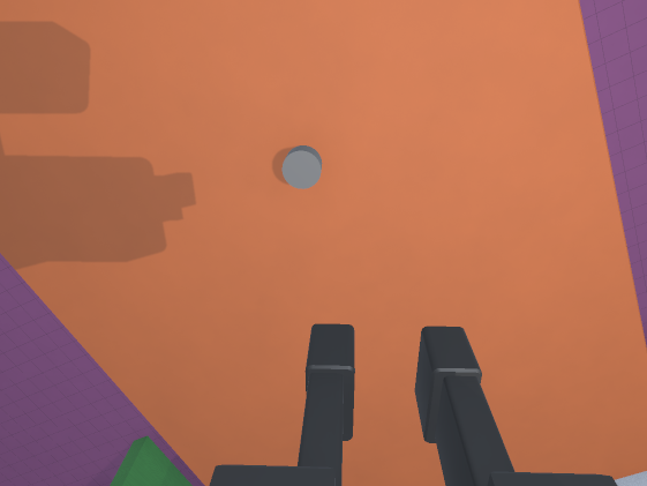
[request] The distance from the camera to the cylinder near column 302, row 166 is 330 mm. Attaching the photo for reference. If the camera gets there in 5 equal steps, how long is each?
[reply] 66 mm.
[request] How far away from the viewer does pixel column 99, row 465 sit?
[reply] Around 1542 mm.
